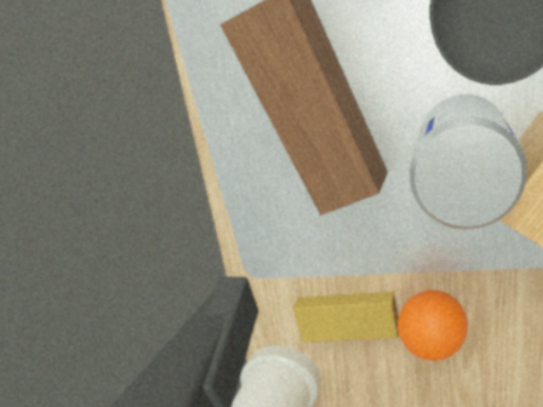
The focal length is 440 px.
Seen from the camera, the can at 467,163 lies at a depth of 0.249 m.
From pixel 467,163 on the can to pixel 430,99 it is 0.116 m.
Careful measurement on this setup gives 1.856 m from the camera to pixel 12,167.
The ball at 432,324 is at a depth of 0.354 m.
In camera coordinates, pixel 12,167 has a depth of 1.856 m.
